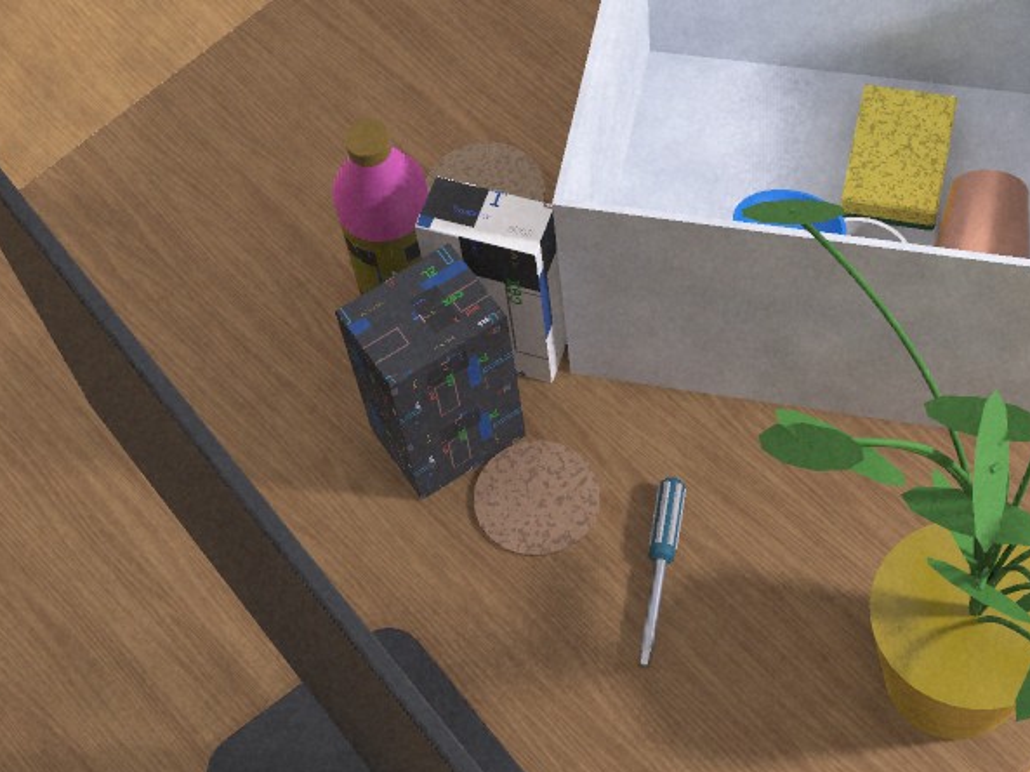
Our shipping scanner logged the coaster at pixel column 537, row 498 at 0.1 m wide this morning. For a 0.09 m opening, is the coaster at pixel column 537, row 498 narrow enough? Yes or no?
No.
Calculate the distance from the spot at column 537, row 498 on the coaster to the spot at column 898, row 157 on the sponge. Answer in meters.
0.43
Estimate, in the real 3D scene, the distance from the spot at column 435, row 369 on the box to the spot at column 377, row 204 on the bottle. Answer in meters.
0.16
